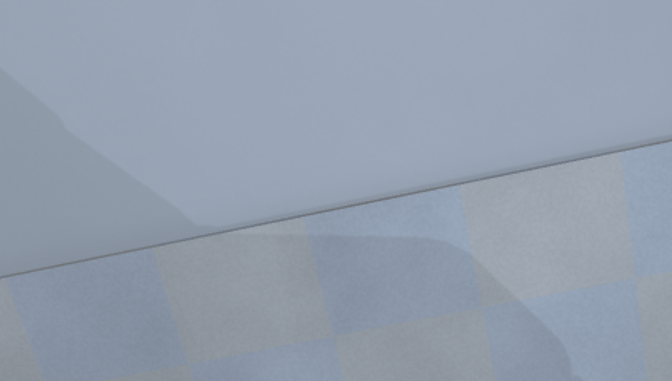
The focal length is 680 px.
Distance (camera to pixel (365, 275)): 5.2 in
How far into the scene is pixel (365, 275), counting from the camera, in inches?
5.2 in
